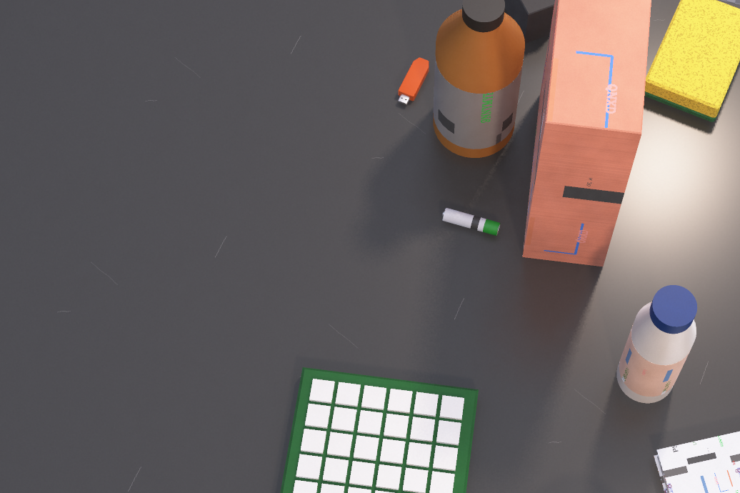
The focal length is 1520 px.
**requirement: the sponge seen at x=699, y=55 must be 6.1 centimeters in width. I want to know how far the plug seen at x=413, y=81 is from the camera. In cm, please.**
roughly 123.1 centimetres

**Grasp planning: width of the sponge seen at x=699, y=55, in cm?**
roughly 6.4 centimetres

